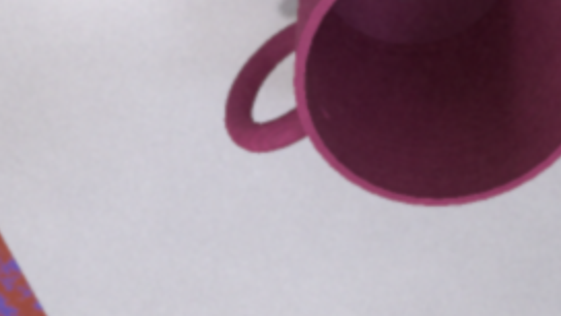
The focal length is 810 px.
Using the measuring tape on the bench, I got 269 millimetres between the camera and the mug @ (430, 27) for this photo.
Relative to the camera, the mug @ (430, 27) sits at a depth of 269 millimetres.
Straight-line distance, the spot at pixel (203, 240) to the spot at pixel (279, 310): 50 millimetres.
